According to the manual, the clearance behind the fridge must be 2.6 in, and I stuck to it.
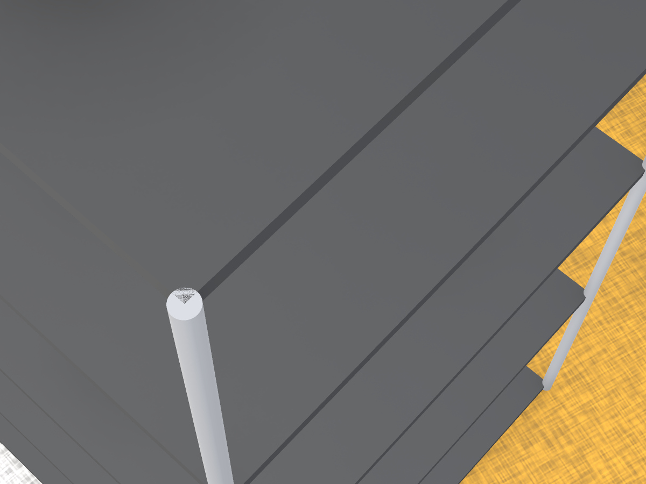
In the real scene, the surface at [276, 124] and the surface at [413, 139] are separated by 7.7 in, point to point.
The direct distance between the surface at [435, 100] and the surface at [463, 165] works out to 1.2 in.
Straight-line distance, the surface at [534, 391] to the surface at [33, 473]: 14.9 in.
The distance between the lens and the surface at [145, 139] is 12 in.
